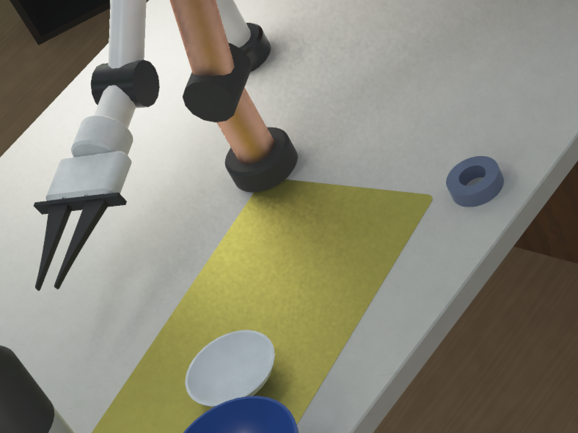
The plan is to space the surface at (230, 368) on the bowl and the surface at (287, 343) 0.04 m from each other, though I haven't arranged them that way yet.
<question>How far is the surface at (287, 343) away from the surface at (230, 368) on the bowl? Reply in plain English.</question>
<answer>Around 0.07 m, point to point.</answer>
